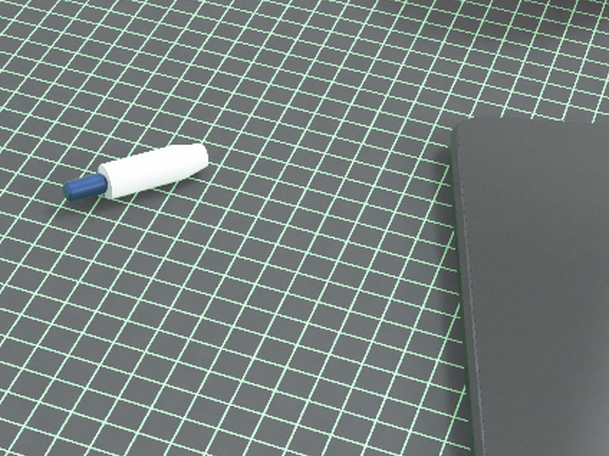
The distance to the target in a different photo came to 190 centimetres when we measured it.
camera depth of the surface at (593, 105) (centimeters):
49
